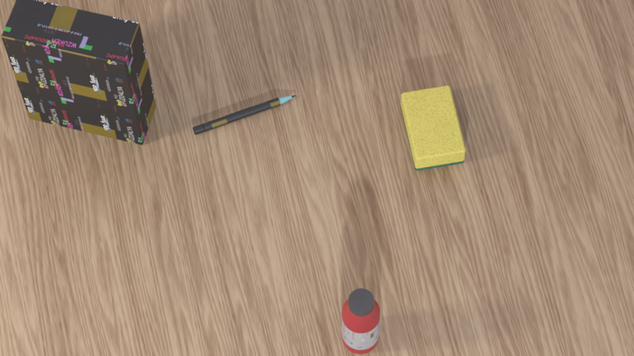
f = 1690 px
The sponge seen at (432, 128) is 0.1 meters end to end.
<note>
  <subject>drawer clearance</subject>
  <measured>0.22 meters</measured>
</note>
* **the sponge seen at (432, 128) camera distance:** 2.07 meters
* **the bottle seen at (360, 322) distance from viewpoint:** 1.9 meters
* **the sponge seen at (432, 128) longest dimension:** 0.1 meters
